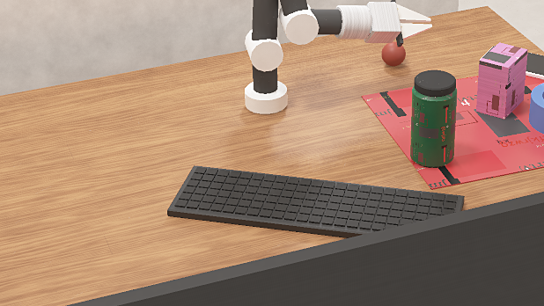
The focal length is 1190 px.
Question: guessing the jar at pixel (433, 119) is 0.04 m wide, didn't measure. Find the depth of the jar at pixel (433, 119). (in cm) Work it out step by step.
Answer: Real span ≈ 6.9 cm
Opposite edges: (411, 118), (455, 120)
Span in pixels = √((455 - 411)² + (120 - 118)²) = 44 px
Depth = focal length · real span / span in pixels = 1190 · 6.9 / 44 = 186.6 cm
